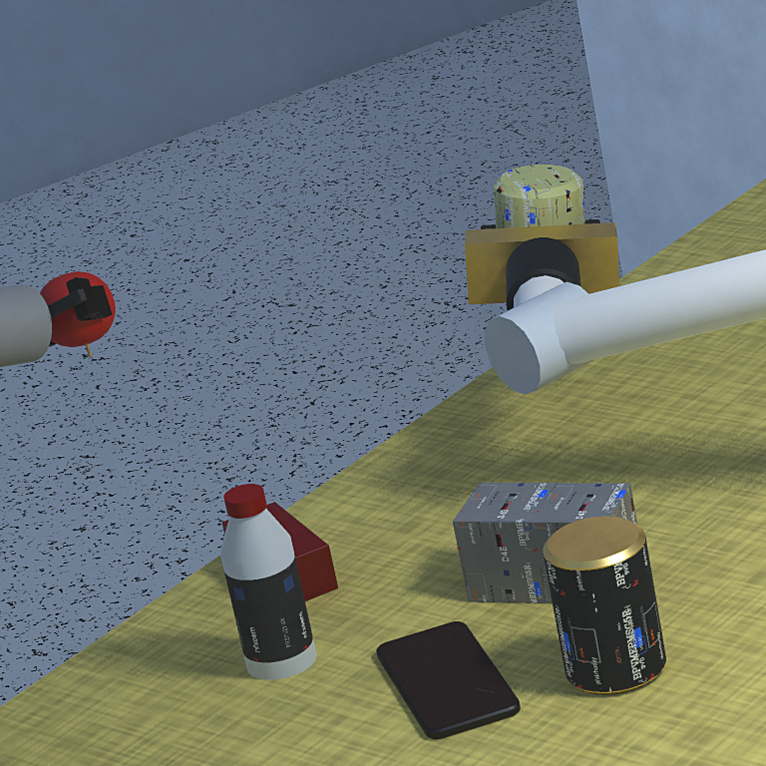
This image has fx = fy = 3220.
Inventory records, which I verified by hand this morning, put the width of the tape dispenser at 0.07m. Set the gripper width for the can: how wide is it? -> 0.07m.
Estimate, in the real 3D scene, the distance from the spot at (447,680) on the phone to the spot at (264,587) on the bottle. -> 0.15m.
